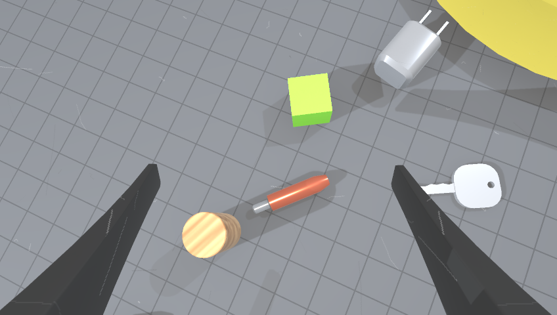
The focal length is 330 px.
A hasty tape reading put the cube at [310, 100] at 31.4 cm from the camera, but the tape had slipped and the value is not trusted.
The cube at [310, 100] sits 19.3 cm from the camera.
